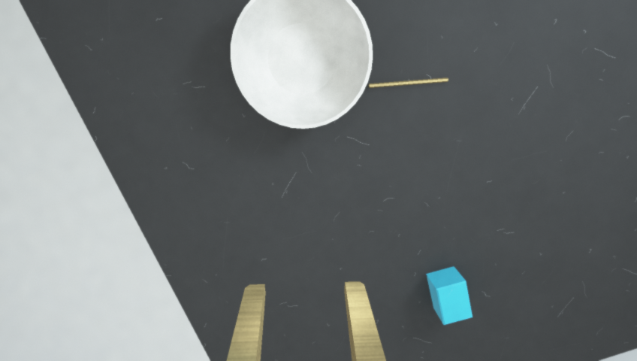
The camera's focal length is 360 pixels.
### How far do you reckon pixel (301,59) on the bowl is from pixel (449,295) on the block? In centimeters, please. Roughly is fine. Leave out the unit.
29

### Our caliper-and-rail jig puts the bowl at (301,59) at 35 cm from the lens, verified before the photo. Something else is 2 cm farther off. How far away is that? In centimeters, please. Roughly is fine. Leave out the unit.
37

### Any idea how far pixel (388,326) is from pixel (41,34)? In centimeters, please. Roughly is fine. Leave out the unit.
47

